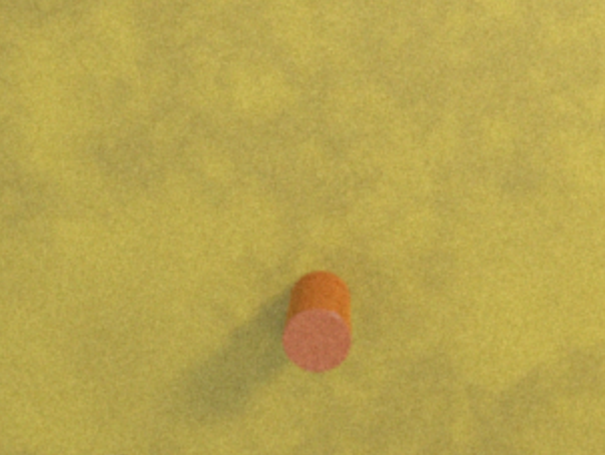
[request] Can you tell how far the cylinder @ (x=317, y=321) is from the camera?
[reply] roughly 11.6 inches
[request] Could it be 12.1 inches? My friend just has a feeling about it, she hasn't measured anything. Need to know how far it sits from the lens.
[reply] roughly 11.6 inches
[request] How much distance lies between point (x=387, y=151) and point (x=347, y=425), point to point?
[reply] roughly 5.3 inches
